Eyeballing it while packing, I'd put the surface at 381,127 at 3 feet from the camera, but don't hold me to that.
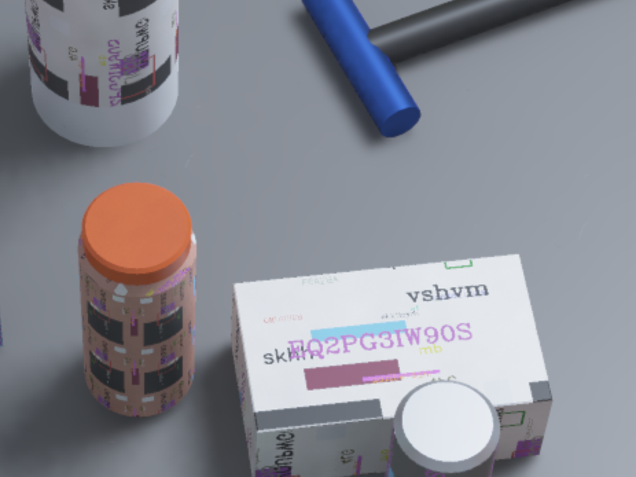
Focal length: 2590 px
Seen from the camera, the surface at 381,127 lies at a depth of 5 feet.
